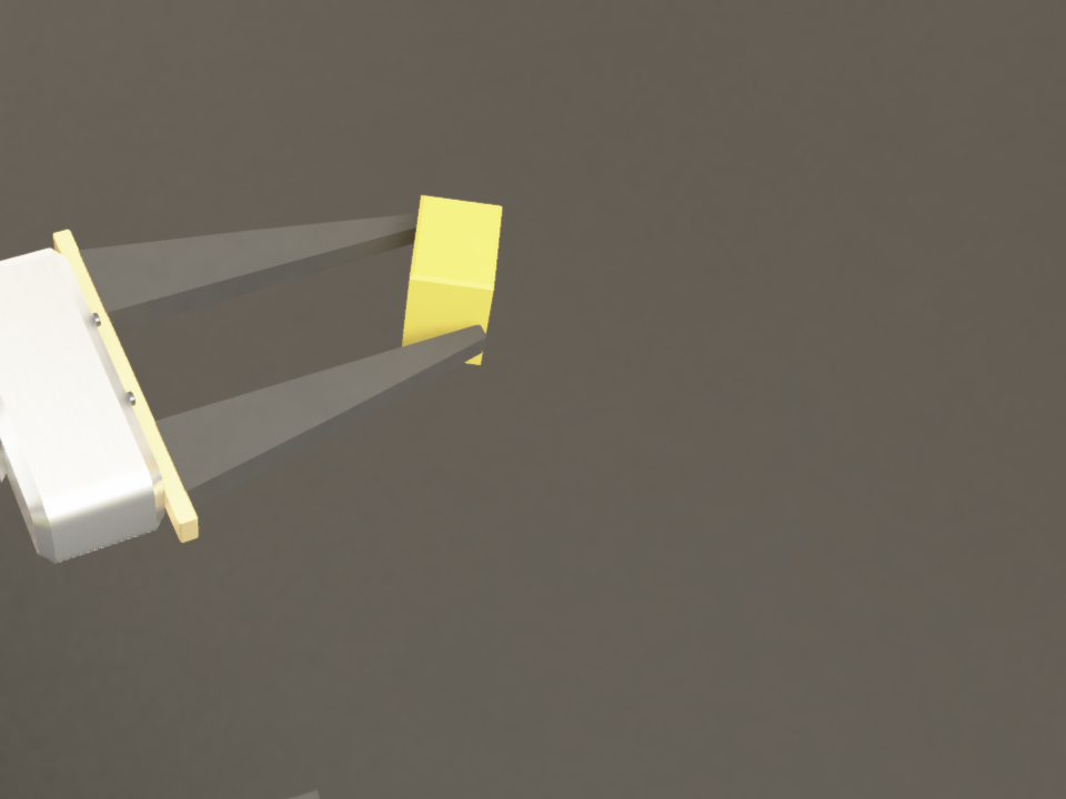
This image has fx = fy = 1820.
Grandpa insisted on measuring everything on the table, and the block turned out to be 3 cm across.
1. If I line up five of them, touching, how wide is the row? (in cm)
15 cm
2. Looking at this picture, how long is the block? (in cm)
~5 cm
